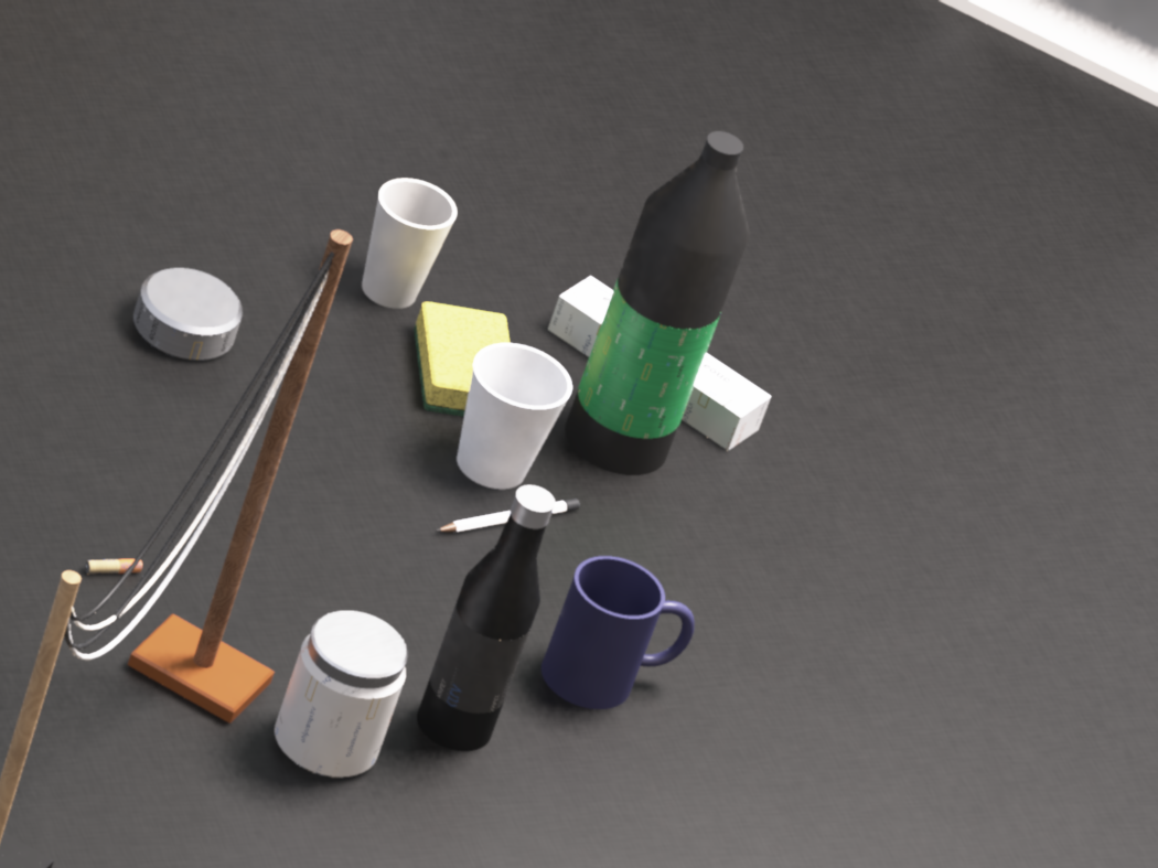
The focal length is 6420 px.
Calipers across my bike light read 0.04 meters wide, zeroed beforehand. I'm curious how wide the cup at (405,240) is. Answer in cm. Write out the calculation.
Distance ≈ 530.6 cm
Edges: (373, 229), (435, 258)
Size in pixels = sqrt((435 - 373)^2 + (258 - 229)^2) = 68 px
Real size = distance * size in pixels / focal length = 530.6 * 68 / 6420 = 5.6 cm
